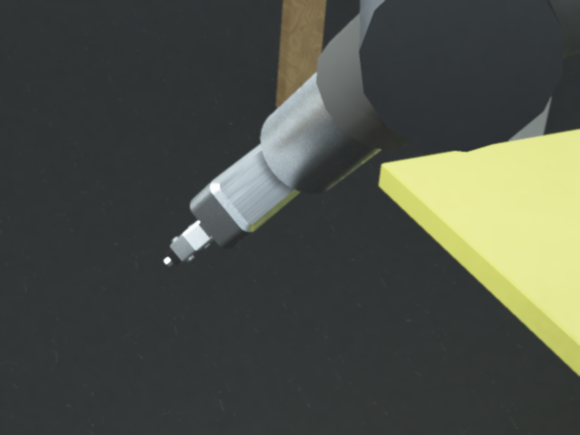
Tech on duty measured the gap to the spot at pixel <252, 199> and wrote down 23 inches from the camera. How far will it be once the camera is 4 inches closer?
It works out to 19 inches.
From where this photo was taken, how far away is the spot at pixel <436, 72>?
Depth: 18.2 inches.
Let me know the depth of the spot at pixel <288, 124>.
Depth: 22.6 inches.
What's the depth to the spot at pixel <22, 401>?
Depth: 65.1 inches.
